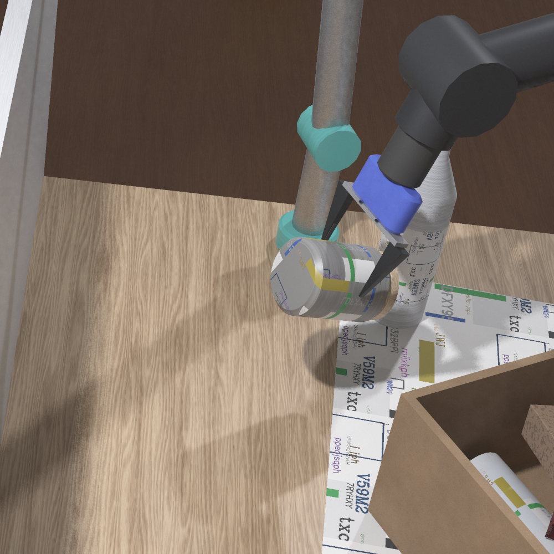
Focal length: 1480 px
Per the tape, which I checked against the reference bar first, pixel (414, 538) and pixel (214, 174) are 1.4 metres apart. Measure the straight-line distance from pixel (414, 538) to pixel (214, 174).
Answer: 1.4 metres.
